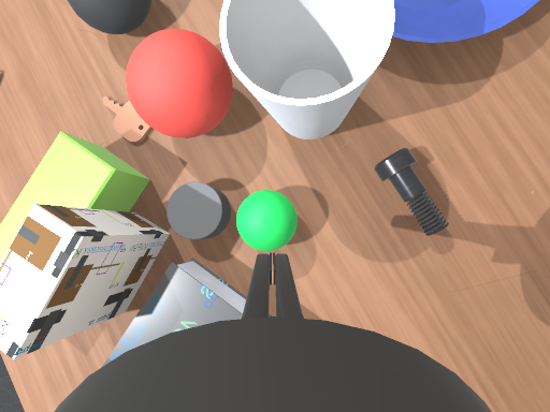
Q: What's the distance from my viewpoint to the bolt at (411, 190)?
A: around 21.3 cm
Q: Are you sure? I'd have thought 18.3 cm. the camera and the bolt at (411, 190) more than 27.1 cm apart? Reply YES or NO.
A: NO
